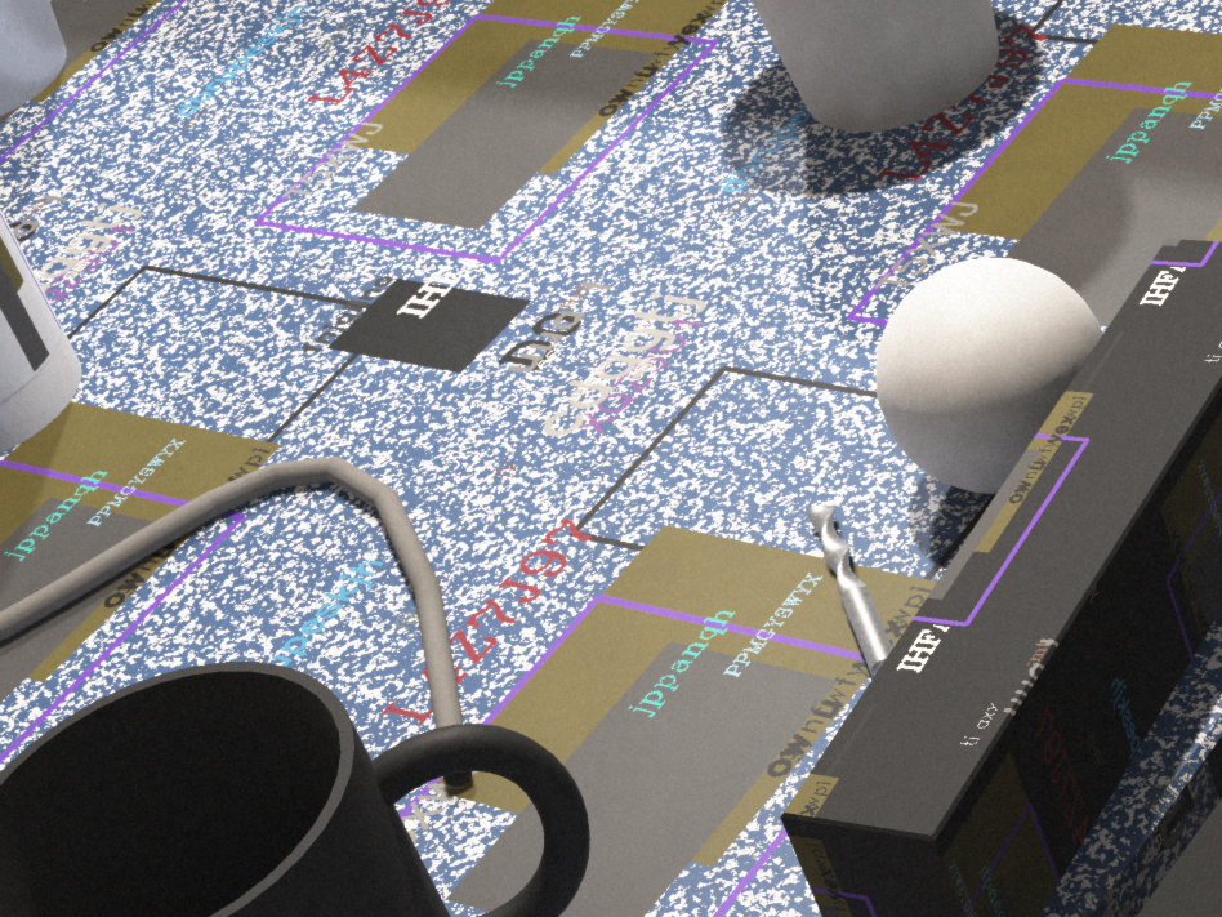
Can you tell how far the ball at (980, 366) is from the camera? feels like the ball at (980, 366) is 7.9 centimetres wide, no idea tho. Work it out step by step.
Real size ≈ 4.5 cm
Edges: (896, 311), (1049, 413)
Apparent size = √((1049 - 896)² + (413 - 311)²) = 184 px
Focal length ≈ 3760 px
Distance from the camera = focal length × real size / apparent size = 3760 × 4.5 / 184 = 92.0 cm
